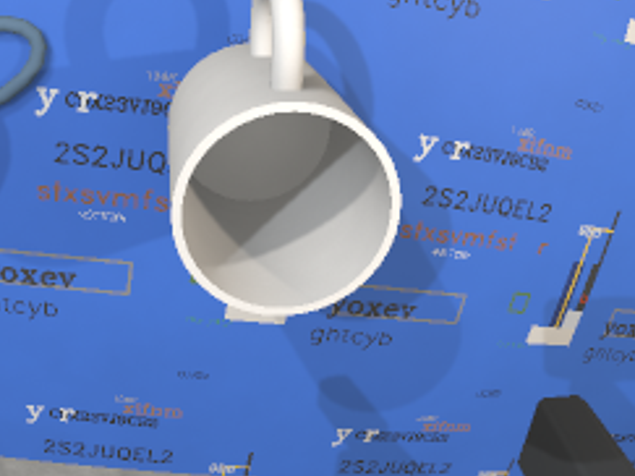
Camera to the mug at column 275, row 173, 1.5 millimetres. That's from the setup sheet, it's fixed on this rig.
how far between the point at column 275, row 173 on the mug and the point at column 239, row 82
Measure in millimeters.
81 millimetres
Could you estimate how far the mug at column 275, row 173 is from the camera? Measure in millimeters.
About 308 millimetres, going by the photo. Is 1.5 millimetres a typo?
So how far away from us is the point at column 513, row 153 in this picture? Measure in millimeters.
331 millimetres
